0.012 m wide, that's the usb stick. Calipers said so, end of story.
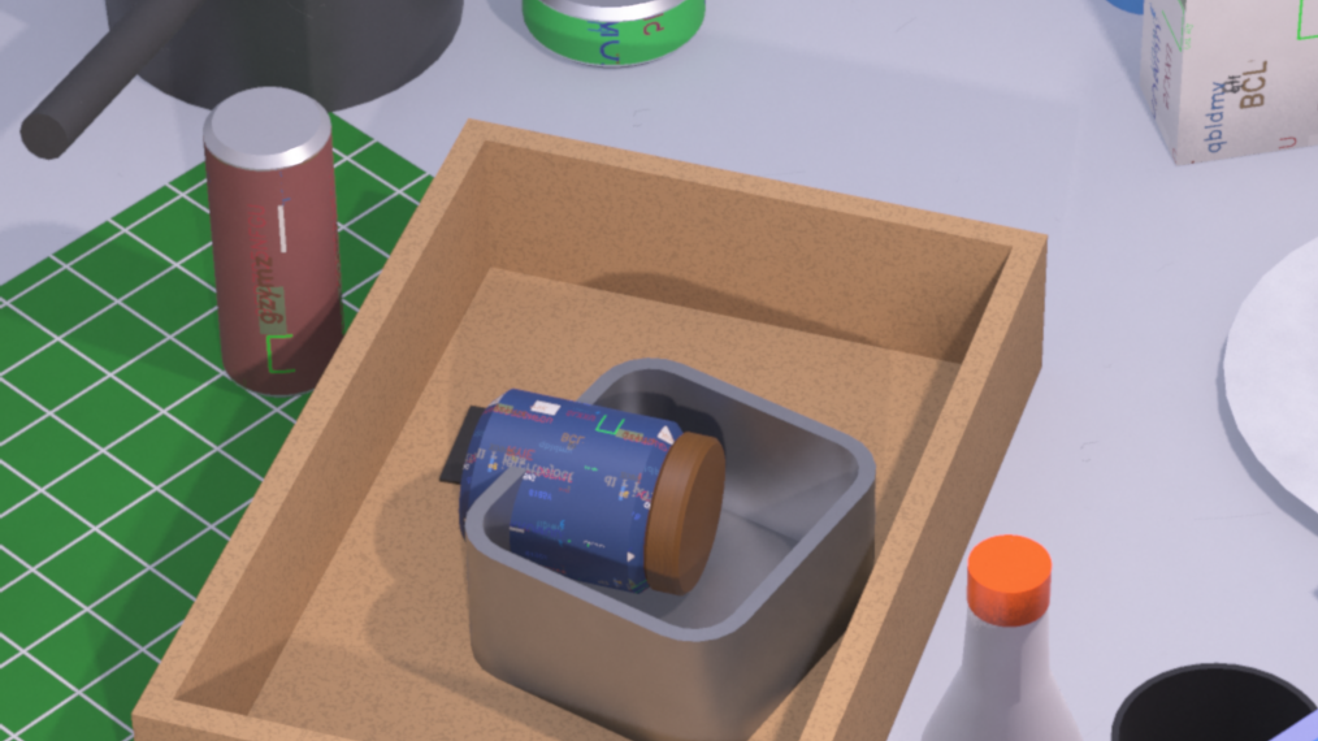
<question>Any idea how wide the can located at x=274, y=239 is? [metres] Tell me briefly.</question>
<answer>roughly 0.05 m</answer>
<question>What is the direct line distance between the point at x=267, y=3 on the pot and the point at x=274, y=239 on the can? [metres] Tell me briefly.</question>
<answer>roughly 0.19 m</answer>
